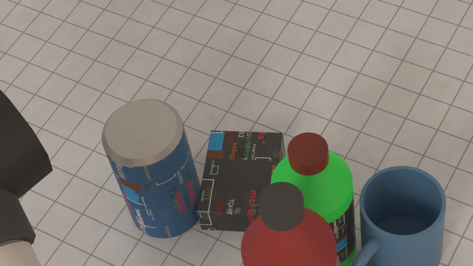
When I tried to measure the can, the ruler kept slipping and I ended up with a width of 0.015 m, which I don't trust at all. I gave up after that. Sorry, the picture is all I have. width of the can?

approx. 0.064 m

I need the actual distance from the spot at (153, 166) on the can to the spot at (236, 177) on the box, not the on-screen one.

approx. 0.108 m

